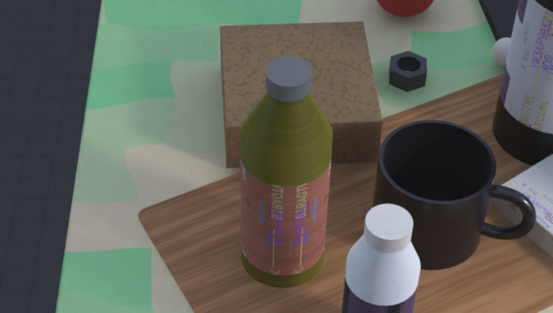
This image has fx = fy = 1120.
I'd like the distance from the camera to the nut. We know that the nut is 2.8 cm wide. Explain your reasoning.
Real size ≈ 2.8 cm (from the question)
Edges: (388, 71), (426, 71)
Apparent size = 426 - 388 = 38 px
Depth = focal length * real size / apparent size = 1120 * 2.8 / 38 = 82.5 cm
